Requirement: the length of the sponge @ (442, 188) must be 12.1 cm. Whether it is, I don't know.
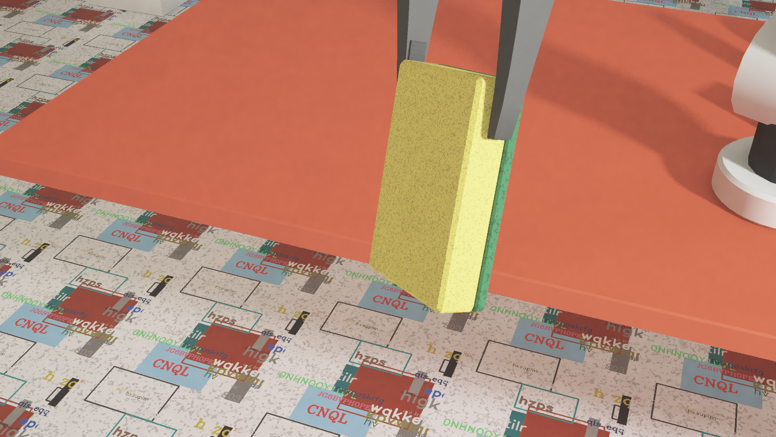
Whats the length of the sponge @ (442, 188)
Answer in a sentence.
I'd put the sponge @ (442, 188) at 11.3 cm.
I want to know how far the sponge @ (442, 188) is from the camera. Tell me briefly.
Approximately 40.1 cm.
